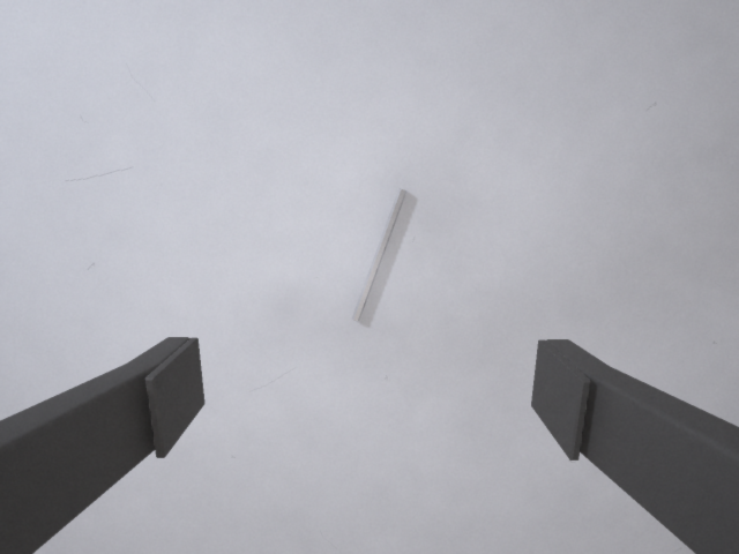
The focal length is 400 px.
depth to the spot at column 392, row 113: 208 millimetres
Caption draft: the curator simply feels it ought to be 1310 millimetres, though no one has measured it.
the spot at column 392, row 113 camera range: 208 millimetres
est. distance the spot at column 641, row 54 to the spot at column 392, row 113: 129 millimetres
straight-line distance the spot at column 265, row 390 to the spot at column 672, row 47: 296 millimetres
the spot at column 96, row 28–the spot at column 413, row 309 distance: 221 millimetres
